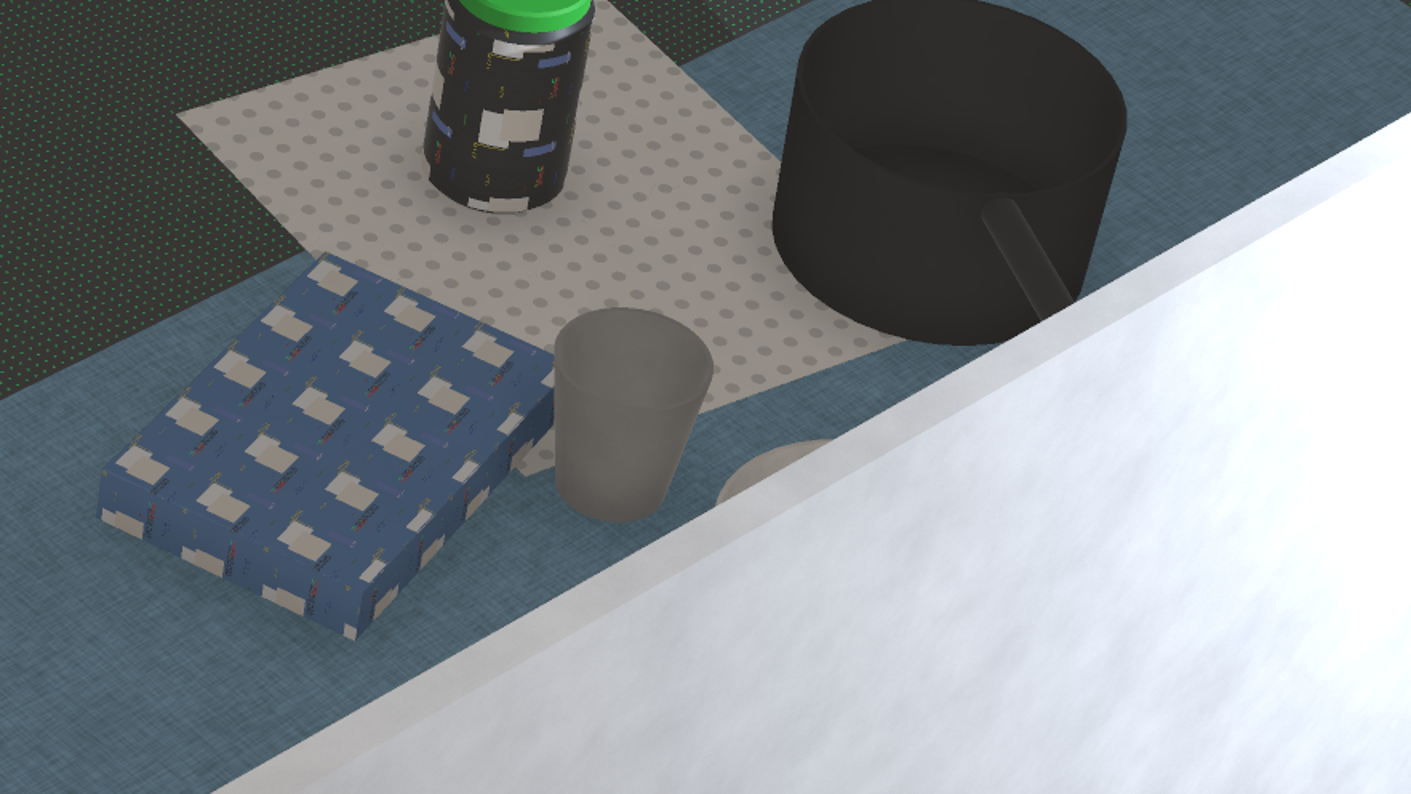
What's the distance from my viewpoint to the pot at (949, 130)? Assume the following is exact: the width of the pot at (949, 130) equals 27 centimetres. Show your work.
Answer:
Actual size = 27.0 cm (your figure)
Endpoints: (788, 126), (1100, 214)
Apparent size = sqrt((1100 - 788)**2 + (214 - 126)**2) = 324 px
Focal length ~ 5510 px
Depth = focal length * actual size / apparent size = 5510 * 27.0 / 324 = 459.2 cm
